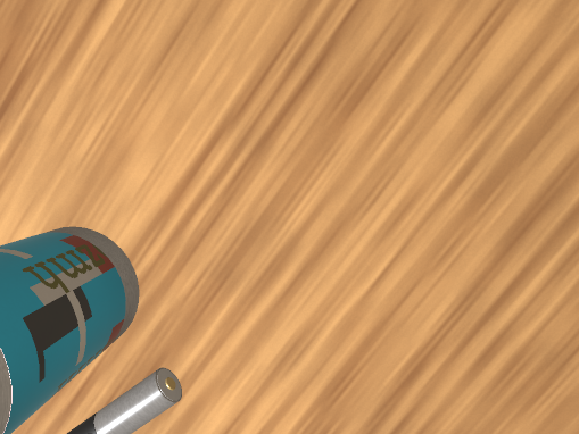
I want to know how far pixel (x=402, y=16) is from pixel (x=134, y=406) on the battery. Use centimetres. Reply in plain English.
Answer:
It's about 21.2 cm.
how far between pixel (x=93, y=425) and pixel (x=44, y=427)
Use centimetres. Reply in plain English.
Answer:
4.2 cm
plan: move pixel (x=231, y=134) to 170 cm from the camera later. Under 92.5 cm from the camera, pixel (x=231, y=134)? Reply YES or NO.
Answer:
YES
